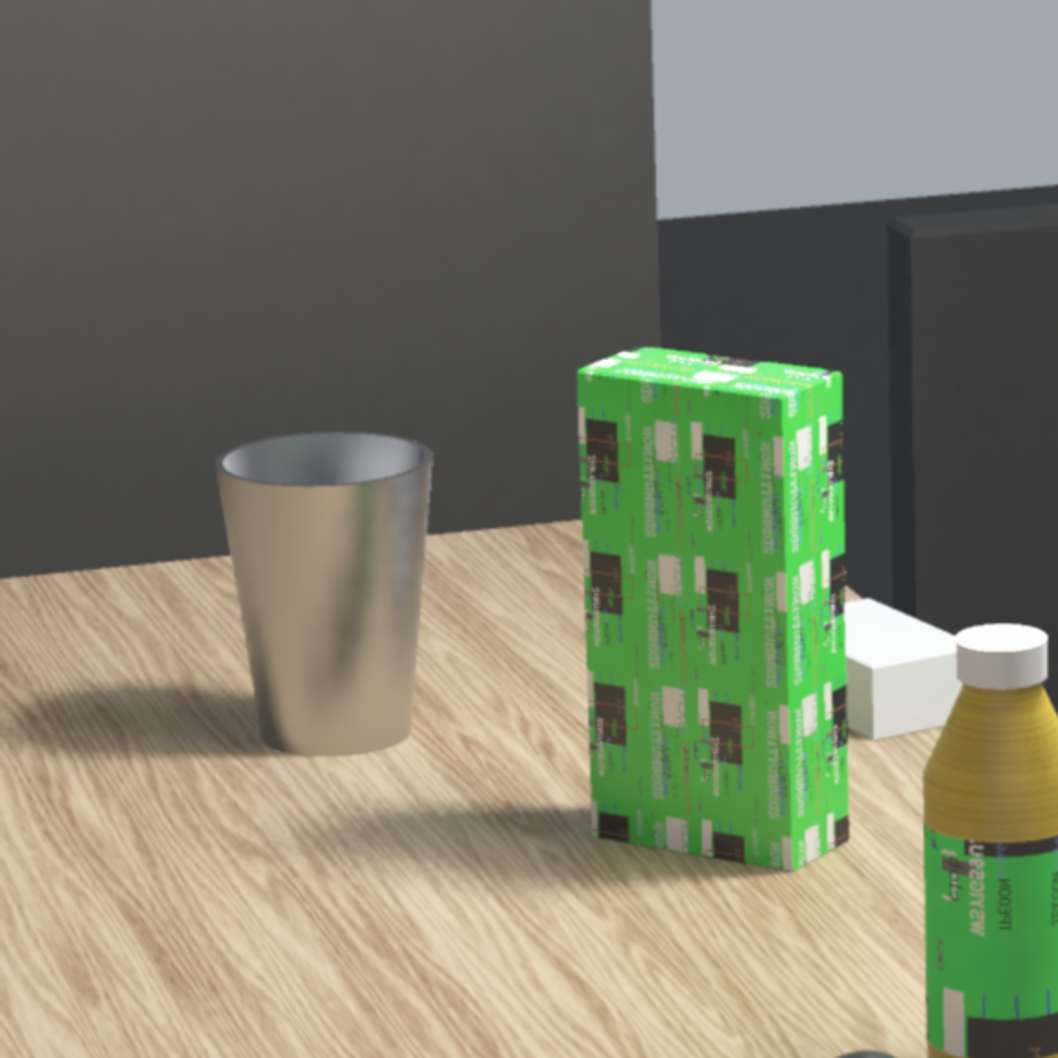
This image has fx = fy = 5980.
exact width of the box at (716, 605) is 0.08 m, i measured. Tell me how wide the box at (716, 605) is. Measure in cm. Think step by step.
Real size ≈ 8.0 cm (as stated)
Answer: 8.0 cm
